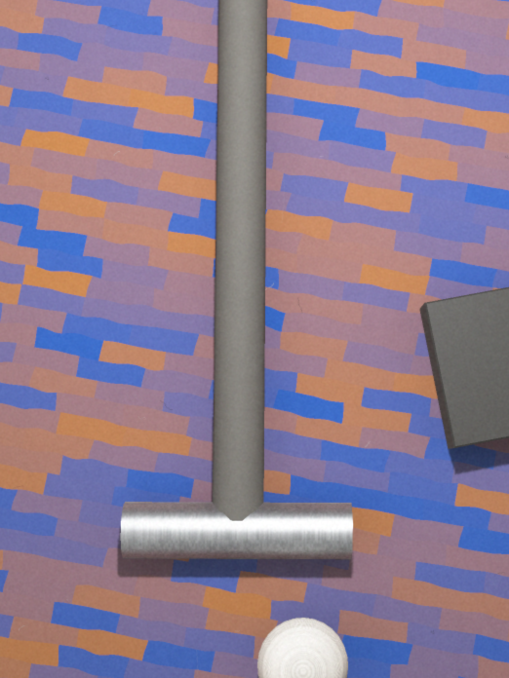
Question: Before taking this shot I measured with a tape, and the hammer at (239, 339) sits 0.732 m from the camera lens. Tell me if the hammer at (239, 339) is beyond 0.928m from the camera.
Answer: No

